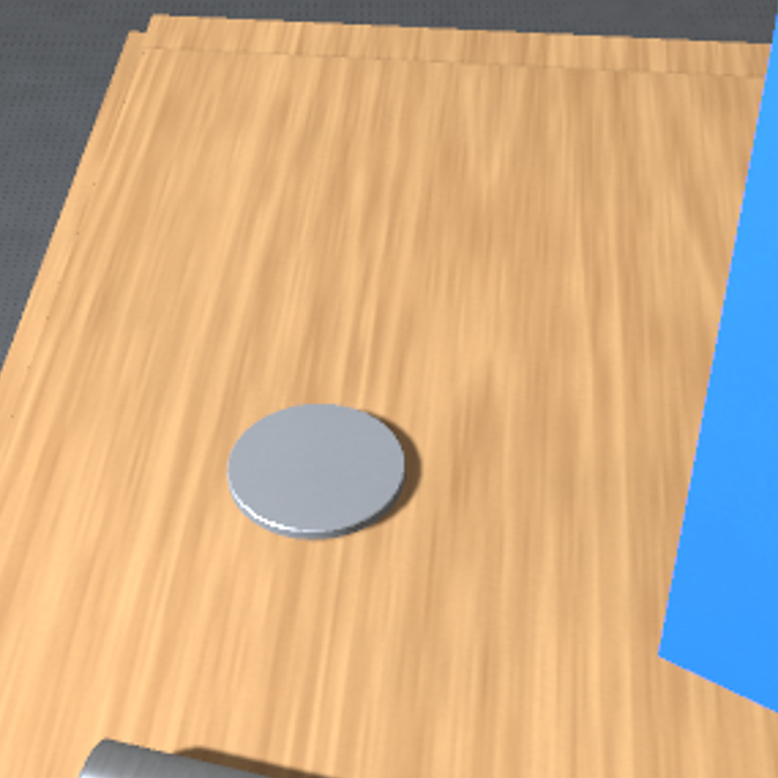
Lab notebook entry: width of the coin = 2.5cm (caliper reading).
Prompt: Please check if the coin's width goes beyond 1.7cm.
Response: yes

